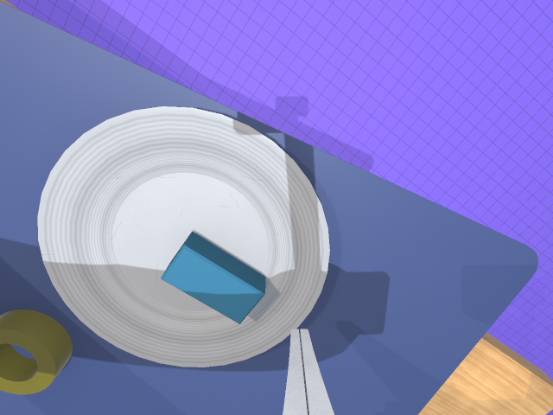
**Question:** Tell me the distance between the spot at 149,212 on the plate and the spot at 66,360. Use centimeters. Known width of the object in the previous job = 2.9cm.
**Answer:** 13

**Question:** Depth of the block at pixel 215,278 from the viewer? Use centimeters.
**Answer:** 18.2

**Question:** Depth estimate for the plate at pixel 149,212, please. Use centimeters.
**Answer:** 19.2

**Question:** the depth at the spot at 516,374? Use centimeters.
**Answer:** 24.6

